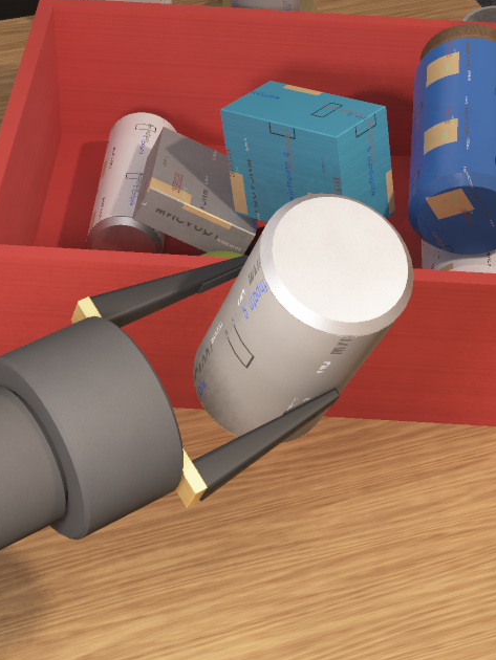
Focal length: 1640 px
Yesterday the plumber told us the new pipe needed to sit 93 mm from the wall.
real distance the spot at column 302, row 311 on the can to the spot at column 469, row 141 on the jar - 422 mm
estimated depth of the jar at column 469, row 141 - 1041 mm
